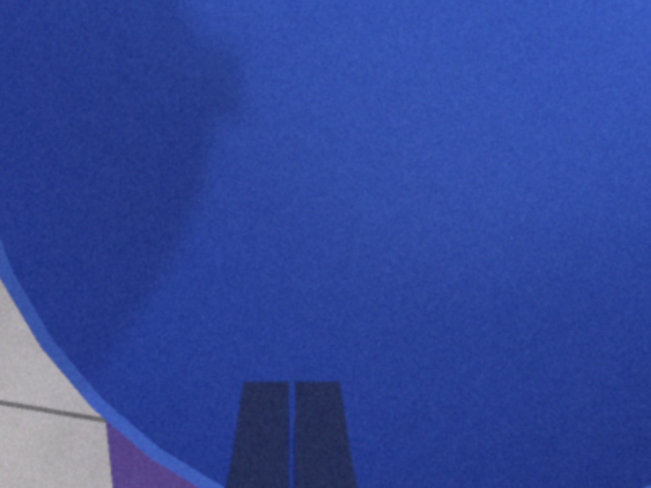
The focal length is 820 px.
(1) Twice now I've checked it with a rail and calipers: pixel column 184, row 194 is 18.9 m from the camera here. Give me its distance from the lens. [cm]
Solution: 18.9 m can't be right. It looks like about 18.9 cm.
